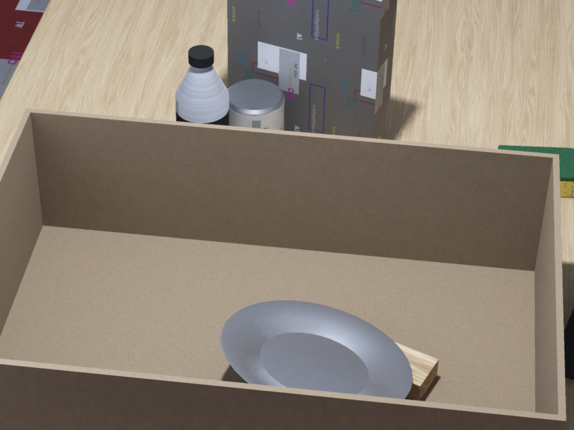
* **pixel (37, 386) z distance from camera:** 142 centimeters
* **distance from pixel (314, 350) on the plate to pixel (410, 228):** 22 centimeters
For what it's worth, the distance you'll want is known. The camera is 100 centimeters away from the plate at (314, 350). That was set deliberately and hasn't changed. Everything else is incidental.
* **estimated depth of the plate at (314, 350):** 100 centimeters
